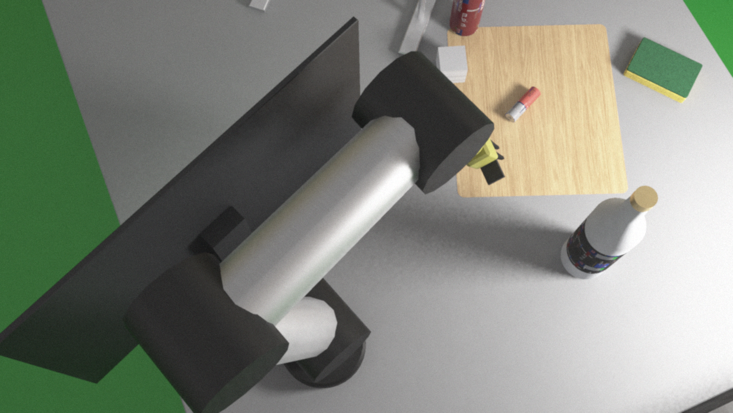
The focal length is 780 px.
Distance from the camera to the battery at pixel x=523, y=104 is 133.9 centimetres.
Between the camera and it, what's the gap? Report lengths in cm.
The depth of the battery at pixel x=523, y=104 is 133.9 centimetres.

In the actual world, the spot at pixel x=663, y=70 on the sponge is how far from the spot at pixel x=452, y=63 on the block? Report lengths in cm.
A straight line from the spot at pixel x=663, y=70 on the sponge to the spot at pixel x=452, y=63 on the block would be 36.5 centimetres long.

